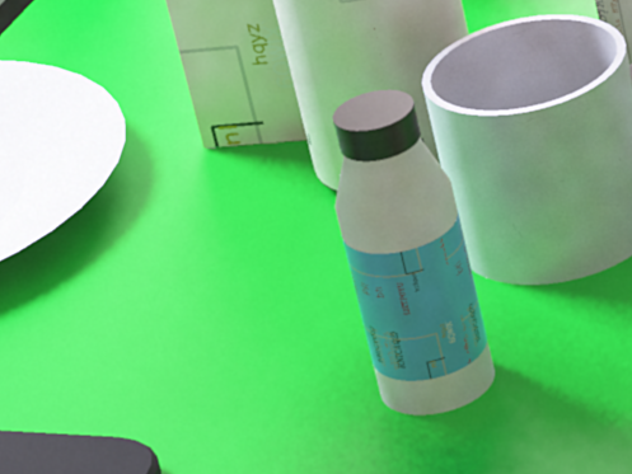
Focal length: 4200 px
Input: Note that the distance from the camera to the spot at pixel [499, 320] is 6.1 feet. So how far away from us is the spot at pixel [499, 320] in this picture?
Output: 6.1 feet
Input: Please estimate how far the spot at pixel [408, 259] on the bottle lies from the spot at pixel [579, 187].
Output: 0.4 feet
